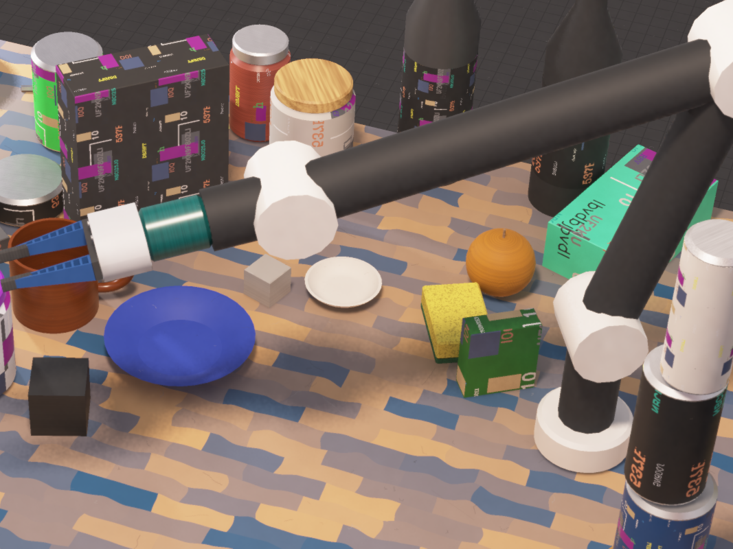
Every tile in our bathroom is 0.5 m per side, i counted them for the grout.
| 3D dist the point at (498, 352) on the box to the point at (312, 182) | 0.3 m |
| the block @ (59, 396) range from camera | 1.8 m |
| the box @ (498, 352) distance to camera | 1.9 m |
